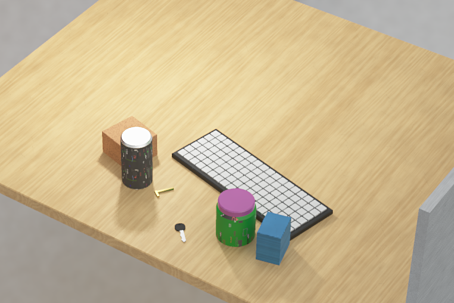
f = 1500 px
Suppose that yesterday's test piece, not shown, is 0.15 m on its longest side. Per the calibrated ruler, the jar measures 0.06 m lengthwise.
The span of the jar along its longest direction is 0.06 m.
